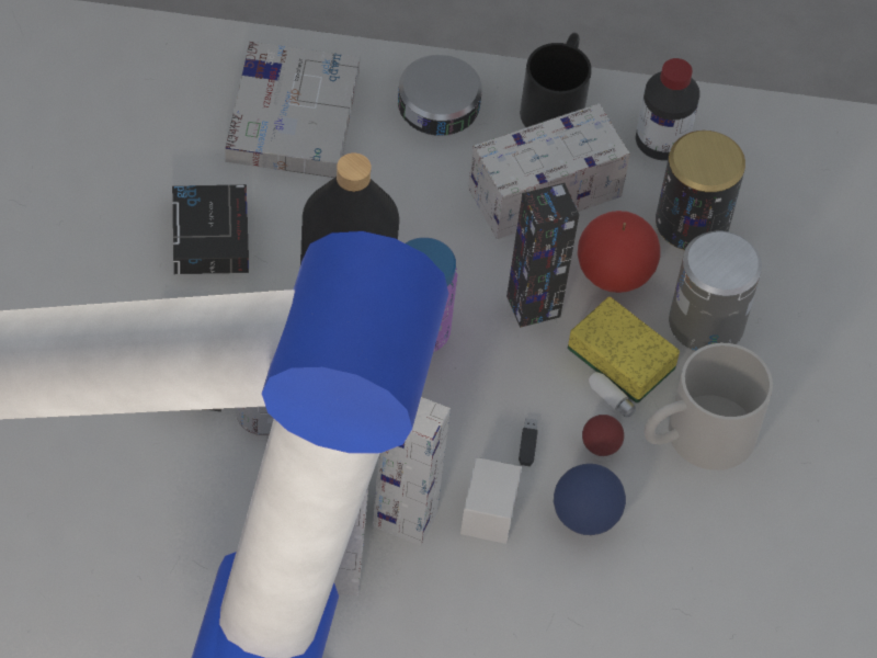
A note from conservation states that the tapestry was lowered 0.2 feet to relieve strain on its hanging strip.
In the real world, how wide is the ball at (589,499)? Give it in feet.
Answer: About 0.2 feet.
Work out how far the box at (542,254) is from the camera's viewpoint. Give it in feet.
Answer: About 8.5 feet.
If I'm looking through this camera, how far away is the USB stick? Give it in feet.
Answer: About 8.6 feet.
